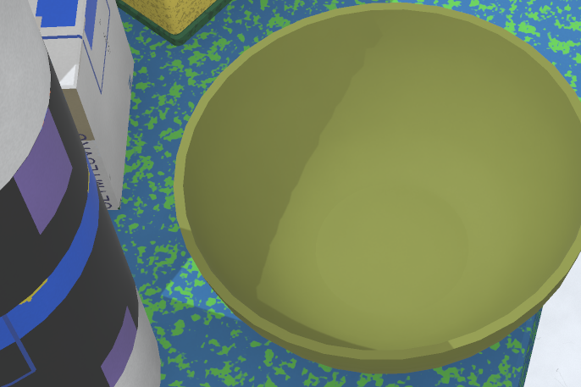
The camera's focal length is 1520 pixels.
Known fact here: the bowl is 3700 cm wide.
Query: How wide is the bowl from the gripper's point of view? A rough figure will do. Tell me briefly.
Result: I think there's been a mix-up: it looks like 13 cm, not 3700 cm.
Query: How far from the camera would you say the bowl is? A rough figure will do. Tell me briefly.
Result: The bowl sits about 52 cm away.
